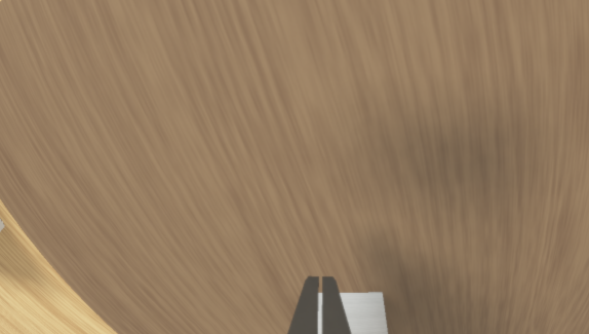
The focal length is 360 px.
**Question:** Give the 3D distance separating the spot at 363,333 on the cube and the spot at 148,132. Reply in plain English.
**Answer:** Taking depth into account, the spot at 363,333 on the cube and the spot at 148,132 are 145 mm apart.

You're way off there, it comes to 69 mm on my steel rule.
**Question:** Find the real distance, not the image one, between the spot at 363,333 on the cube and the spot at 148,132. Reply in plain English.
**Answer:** A string stretched from the spot at 363,333 on the cube to the spot at 148,132 would measure 69 mm.

